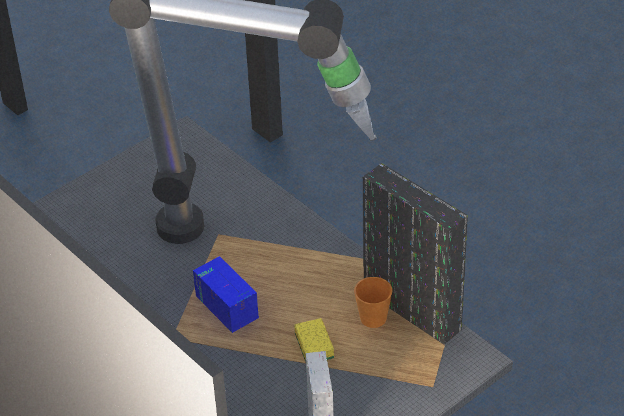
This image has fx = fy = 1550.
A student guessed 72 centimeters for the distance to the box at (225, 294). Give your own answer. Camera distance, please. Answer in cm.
305
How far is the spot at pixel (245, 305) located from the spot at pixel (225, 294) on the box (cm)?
4
